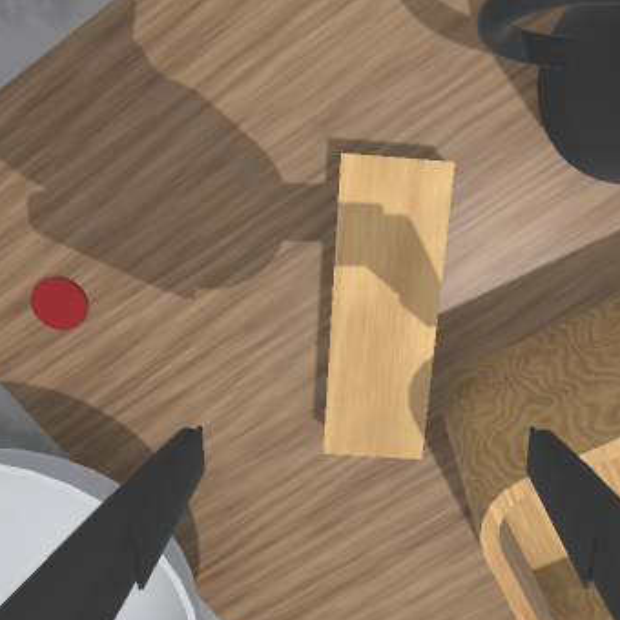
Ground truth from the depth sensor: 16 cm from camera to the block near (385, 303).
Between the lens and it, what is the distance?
16 cm
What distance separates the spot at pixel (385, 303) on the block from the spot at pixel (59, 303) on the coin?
~11.7 cm
